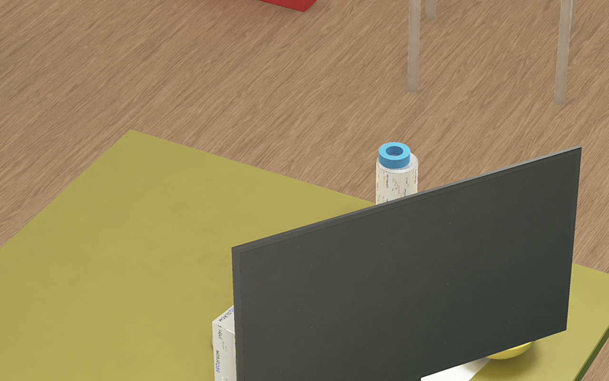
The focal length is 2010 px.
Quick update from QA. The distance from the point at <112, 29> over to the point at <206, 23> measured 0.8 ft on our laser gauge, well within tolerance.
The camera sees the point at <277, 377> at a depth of 9.3 ft.
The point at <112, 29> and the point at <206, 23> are 0.8 ft apart.
